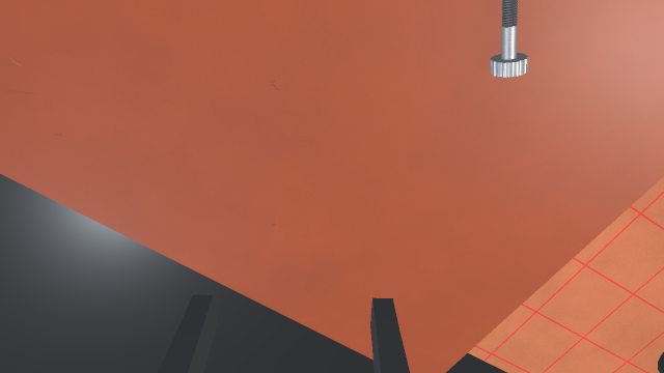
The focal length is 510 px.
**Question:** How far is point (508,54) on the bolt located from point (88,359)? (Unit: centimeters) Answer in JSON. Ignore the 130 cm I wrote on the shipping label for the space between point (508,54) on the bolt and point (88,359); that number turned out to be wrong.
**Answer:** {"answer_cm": 157.7}

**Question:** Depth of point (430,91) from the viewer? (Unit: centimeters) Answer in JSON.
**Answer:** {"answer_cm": 21.8}

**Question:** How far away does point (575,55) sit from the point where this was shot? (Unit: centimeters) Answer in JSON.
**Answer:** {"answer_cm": 21.3}

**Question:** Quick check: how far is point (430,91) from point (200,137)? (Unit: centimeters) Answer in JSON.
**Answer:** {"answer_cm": 10.1}

